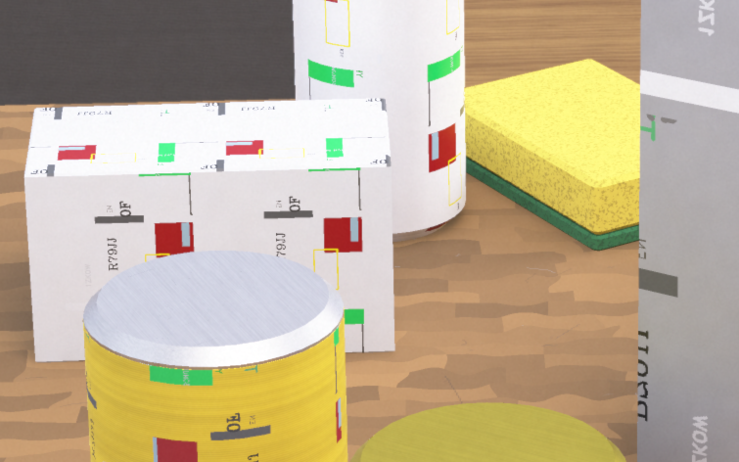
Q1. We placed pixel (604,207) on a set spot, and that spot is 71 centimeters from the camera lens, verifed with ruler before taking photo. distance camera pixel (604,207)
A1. From what you told me, 71 centimeters.

